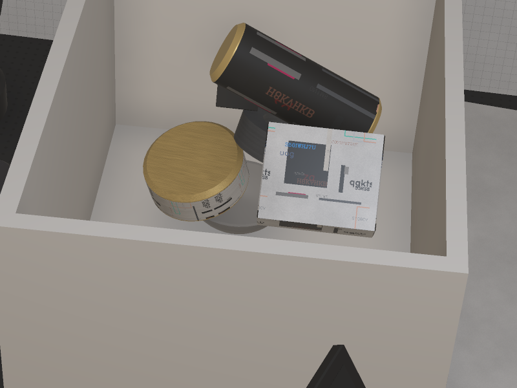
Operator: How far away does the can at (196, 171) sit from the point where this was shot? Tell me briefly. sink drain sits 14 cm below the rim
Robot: 121.5 cm.
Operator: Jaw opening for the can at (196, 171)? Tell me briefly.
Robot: About 8.4 cm across.
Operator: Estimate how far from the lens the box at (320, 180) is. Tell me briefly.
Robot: Around 114 cm.
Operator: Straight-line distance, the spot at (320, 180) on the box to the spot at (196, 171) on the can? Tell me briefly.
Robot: approx 12.5 cm
